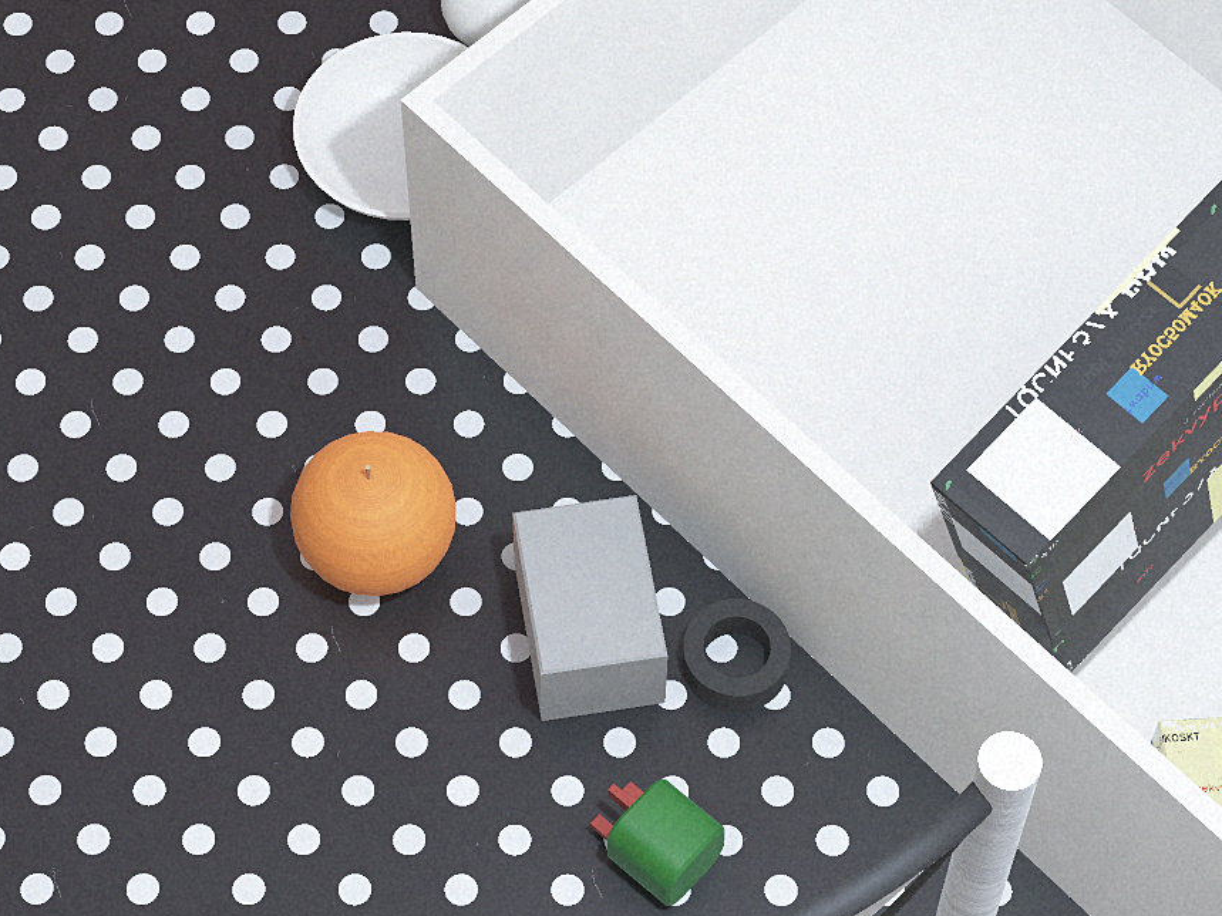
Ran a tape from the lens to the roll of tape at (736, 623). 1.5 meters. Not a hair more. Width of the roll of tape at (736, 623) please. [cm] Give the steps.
Distance from the camera ≈ 150.0 cm (your figure)
Endpoints: (683, 655), (790, 655)
Apparent size = 790 - 683 = 107 px
Focal length ≈ 3310 px
True size = distance from the camera · apparent size / focal length = 150.0 · 107 / 3310 = 4.8 cm
